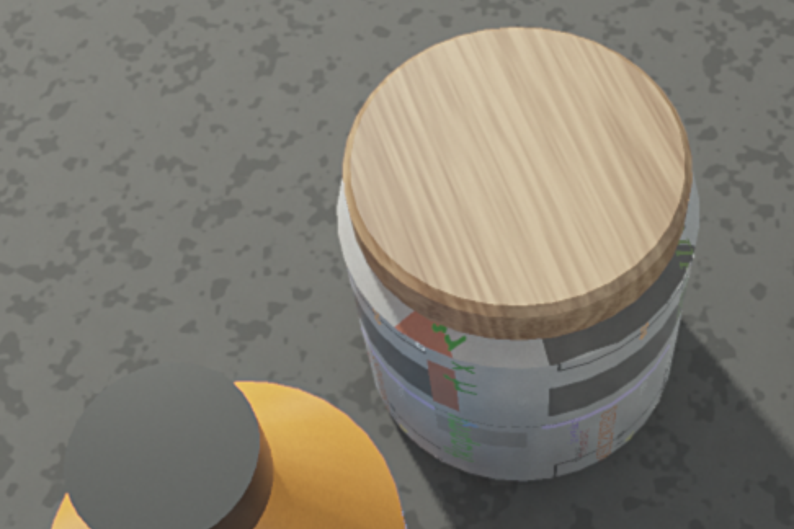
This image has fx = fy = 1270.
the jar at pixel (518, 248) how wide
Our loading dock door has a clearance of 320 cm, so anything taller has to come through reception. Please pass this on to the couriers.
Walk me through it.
Distance ≈ 30.2 cm
Edge pixels: (343, 253), (693, 253)
Size in the image = 693 − 343 = 350 px
True size = distance × size in the image ÷ focal length = 30.2 × 350 ÷ 1270 = 8.3 cm
